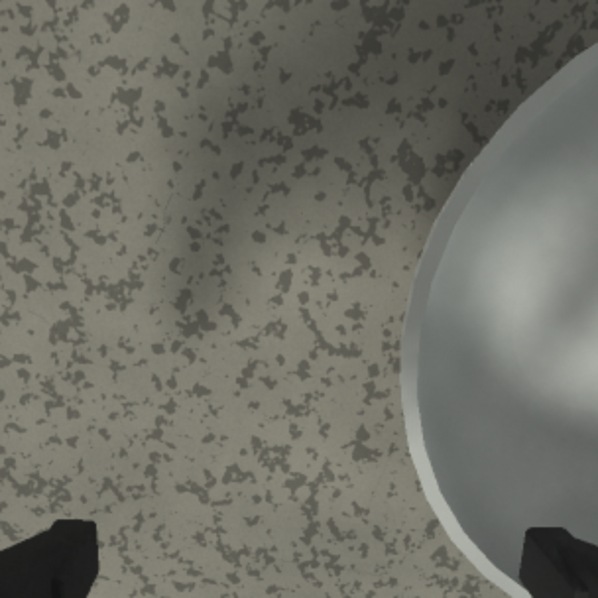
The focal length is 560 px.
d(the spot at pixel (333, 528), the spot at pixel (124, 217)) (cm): 10
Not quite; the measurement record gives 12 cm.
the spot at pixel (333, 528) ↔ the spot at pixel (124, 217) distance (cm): 12
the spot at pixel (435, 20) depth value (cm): 16
